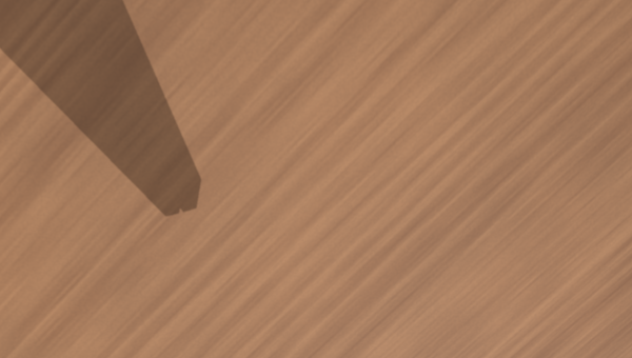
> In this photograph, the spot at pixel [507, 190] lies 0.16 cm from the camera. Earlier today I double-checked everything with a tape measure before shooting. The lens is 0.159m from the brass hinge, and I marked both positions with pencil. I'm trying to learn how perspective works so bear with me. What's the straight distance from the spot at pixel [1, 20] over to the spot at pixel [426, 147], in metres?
~0.095m
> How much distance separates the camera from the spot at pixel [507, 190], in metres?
That 0.16 cm doesn't fit this picture. I'd estimate 0.162m.
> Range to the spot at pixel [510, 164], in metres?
~0.159m
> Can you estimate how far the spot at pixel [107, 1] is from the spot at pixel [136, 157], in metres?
~0.033m
